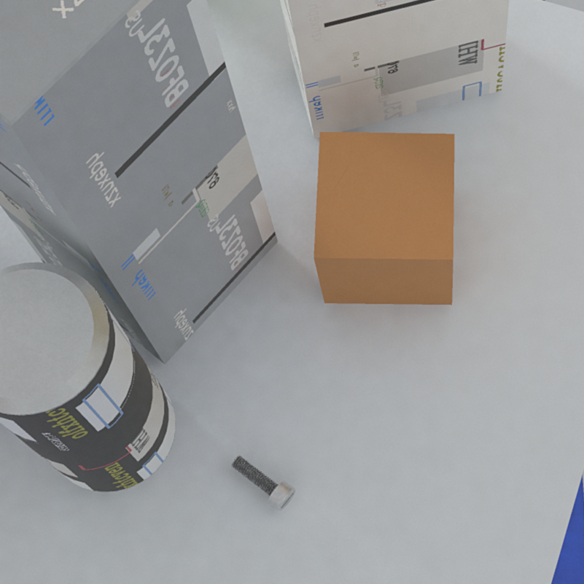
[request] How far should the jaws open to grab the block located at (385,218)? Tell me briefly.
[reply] roughly 5.5cm
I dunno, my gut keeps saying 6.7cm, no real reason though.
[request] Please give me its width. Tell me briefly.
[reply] 5.5cm wide.
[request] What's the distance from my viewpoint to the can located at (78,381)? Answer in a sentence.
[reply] I'd say 45.8cm.
